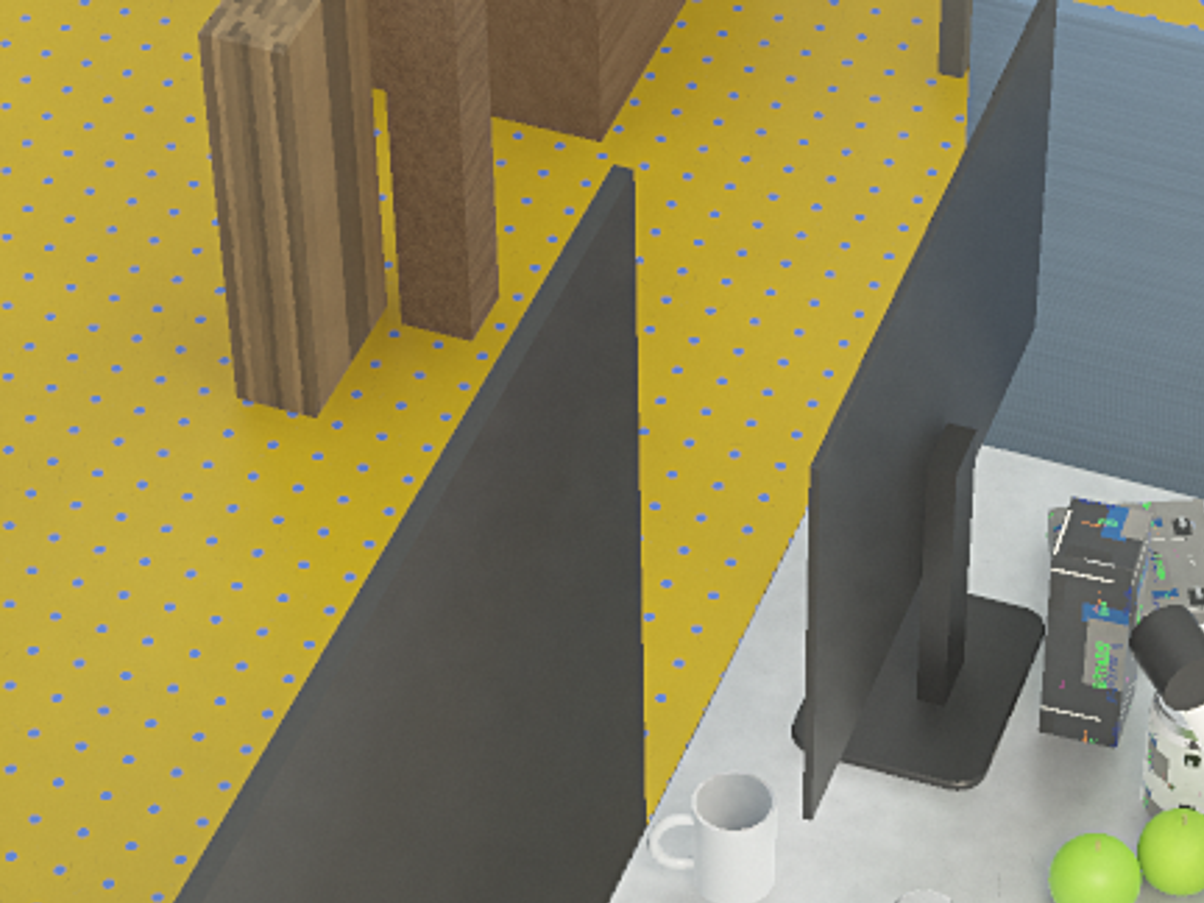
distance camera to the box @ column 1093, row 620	3.63m
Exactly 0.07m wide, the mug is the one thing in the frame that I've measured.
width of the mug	0.07m
